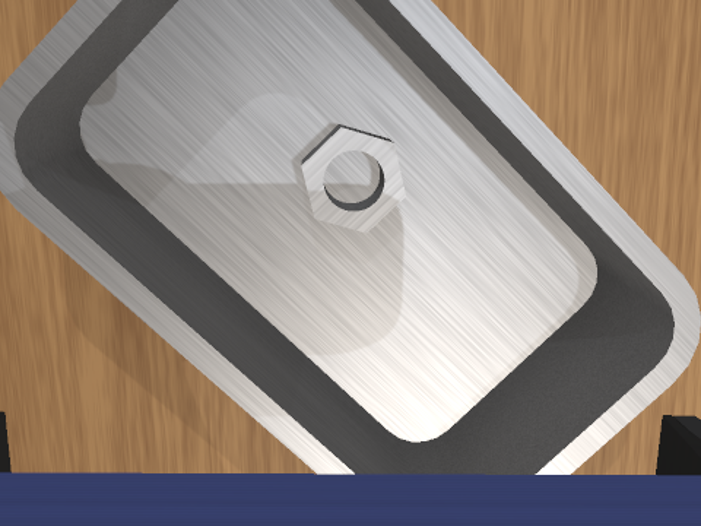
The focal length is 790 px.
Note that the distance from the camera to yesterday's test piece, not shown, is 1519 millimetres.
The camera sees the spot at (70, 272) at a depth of 290 millimetres.
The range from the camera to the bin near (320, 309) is 296 millimetres.
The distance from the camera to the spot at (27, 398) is 301 millimetres.
